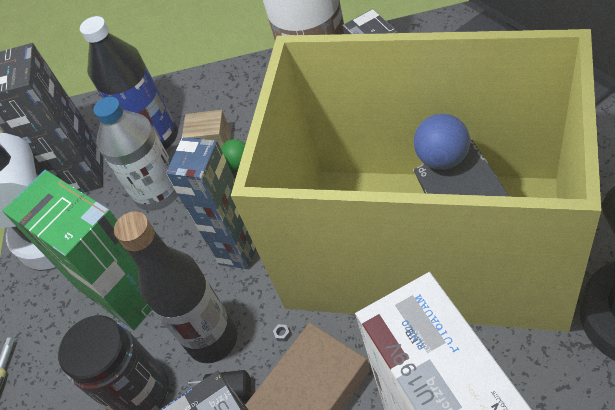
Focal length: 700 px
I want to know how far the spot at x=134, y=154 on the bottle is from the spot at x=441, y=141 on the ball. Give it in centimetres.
35.7 centimetres
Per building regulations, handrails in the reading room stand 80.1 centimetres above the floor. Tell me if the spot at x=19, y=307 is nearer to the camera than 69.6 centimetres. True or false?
False
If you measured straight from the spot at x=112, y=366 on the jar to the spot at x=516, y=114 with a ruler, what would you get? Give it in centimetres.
47.6 centimetres
